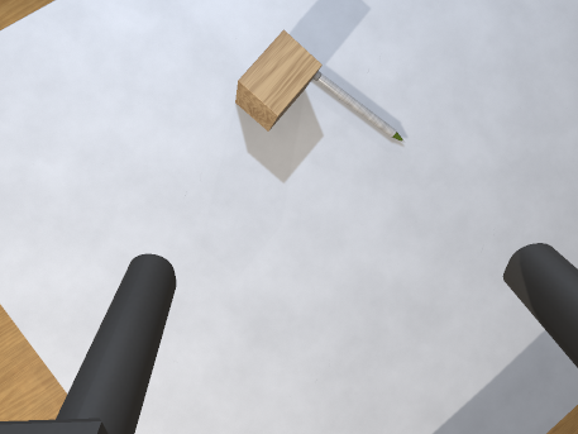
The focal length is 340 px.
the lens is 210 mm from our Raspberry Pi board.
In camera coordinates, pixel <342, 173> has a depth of 382 mm.
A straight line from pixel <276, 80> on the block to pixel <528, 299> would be 258 mm long.
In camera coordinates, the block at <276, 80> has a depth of 297 mm.
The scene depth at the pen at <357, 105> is 372 mm.
